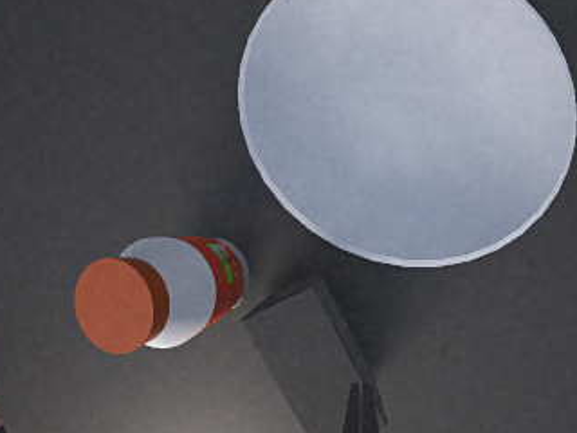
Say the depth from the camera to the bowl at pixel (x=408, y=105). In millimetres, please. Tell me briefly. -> That's 215 millimeters.
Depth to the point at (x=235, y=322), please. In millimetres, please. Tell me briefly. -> About 224 millimeters.
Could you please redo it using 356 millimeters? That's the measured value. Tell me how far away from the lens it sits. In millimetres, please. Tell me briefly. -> The stated value is 356 millimeters.
